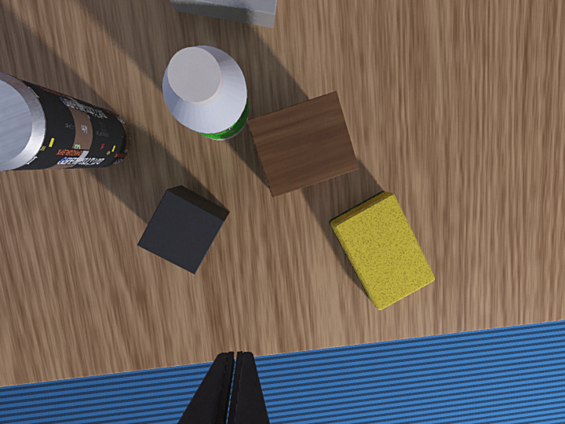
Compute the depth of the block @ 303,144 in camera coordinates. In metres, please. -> 0.243 metres from the camera.
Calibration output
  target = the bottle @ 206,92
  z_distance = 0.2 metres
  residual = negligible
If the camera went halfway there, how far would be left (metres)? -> Going by the figure you gave, it's 0.1 metres.
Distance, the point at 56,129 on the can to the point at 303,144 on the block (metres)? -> 0.162 metres
